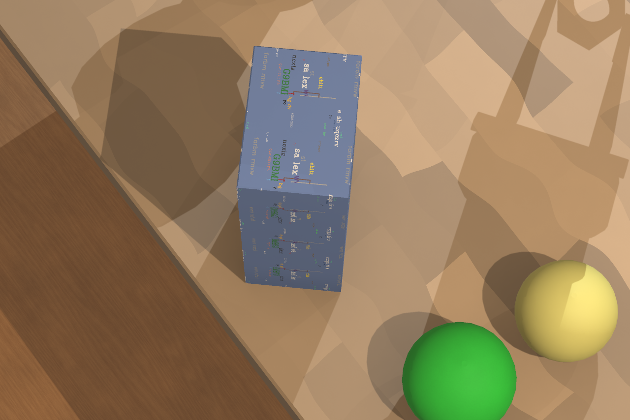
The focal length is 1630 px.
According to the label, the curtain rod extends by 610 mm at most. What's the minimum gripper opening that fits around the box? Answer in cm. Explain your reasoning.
Distance from the camera ≈ 94.3 cm
Edge pixels: (239, 163), (351, 173)
Apparent size = √((351 - 239)² + (173 - 163)²) = 112 px
Real size = distance from the camera × apparent size / focal length = 94.3 × 112 / 1630 = 6.5 cm
